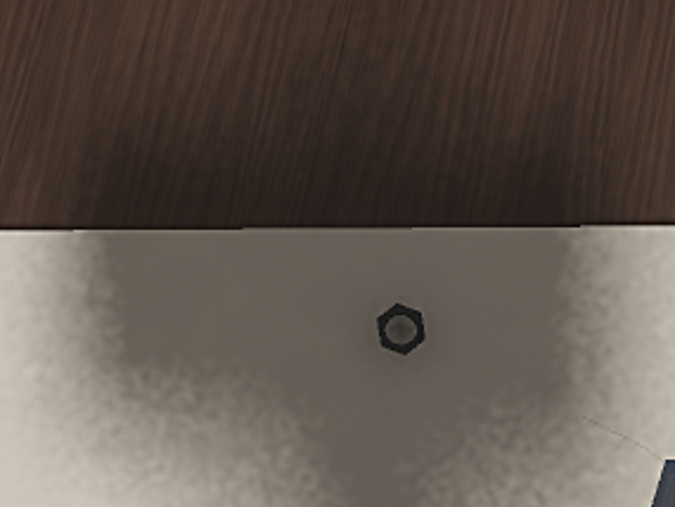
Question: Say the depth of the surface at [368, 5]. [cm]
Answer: about 25.1 centimetres

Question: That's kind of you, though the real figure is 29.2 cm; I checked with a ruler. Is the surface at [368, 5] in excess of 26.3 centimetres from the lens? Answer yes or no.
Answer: yes

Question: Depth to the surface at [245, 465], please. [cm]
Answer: about 27.1 centimetres

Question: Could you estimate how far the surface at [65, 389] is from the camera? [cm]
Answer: about 27.6 centimetres

